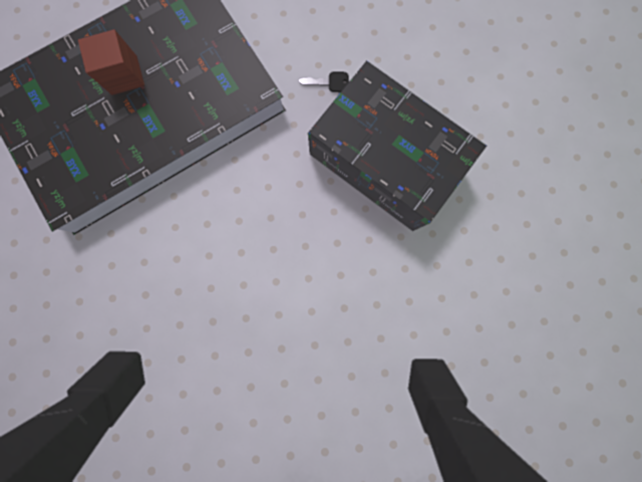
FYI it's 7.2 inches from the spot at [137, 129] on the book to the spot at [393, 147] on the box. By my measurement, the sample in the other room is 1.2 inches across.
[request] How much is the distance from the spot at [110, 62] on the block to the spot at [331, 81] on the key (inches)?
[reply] 6 inches.
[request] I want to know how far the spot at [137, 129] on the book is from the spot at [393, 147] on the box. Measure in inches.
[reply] 7.2 inches.
